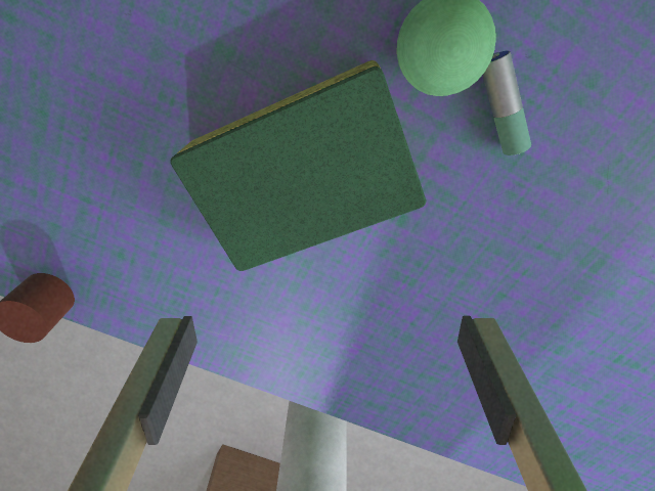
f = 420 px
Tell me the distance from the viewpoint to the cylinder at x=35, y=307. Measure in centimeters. The camera is 26.2 centimetres from the cylinder at x=35, y=307.
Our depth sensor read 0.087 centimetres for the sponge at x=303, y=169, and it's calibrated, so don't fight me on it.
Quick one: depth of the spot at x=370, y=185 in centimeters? Close to 21.2 centimetres.
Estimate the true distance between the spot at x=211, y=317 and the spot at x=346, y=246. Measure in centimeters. Around 11.3 centimetres, point to point.
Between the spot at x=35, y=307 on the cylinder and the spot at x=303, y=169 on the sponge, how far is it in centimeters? 19.5 centimetres
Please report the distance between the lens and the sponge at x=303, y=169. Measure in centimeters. About 20.9 centimetres, going by the photo. Is 0.087 centimetres a typo?
